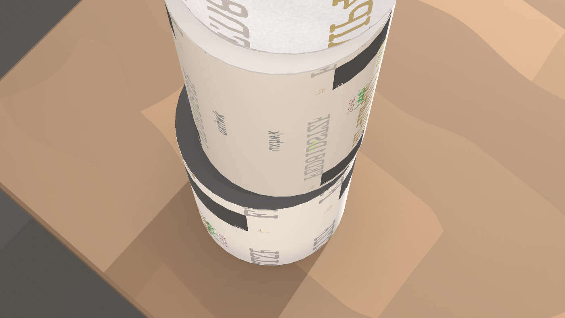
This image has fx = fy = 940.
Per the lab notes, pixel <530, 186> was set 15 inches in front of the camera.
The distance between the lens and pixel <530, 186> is 15 inches.
